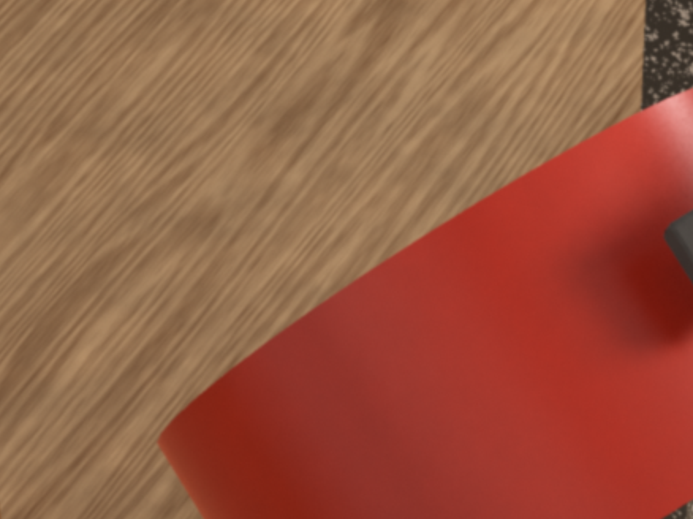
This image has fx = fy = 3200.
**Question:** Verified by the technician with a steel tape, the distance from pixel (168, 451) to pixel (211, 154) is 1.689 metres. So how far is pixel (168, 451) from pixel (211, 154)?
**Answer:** 1.689 metres

